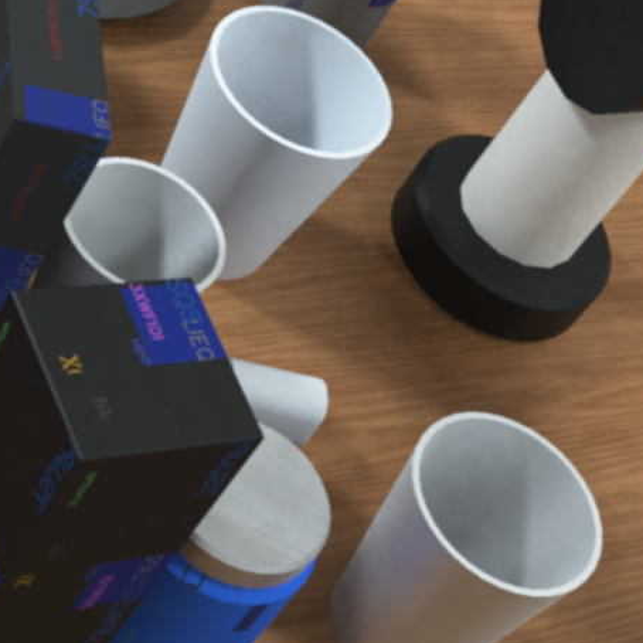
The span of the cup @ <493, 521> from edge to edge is 8 centimeters.
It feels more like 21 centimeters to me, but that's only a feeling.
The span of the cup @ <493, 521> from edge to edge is 8 centimeters.
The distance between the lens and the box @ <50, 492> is 74.5 centimeters.
